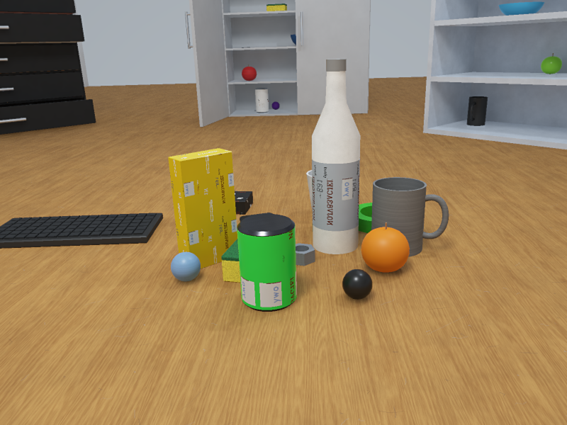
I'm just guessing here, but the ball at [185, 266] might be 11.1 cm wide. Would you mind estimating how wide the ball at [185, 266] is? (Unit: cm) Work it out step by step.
Distance from the camera ≈ 68.9 cm
Edge pixels: (171, 266), (200, 266)
Apparent size = 200 - 171 = 29 px
Focal length ≈ 480 px
Physical size = distance from the camera · apparent size / focal length = 68.9 · 29 / 480 = 4.2 cm
